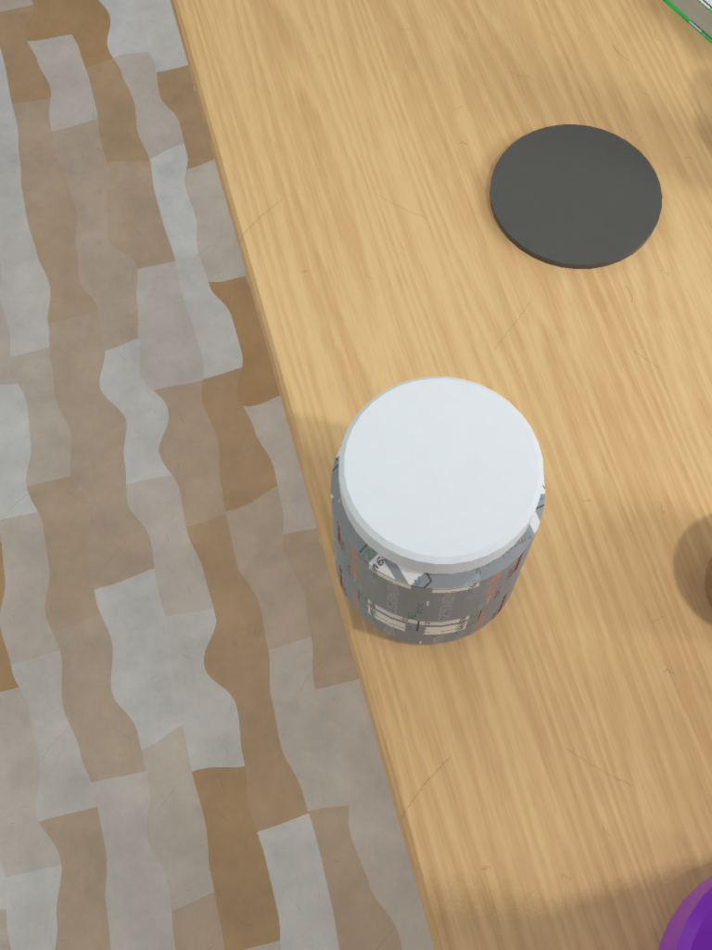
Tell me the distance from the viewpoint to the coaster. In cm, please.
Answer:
57.4cm.
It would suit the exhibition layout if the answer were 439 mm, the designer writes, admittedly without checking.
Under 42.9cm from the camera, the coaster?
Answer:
No.
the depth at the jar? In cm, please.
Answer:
40.1cm.
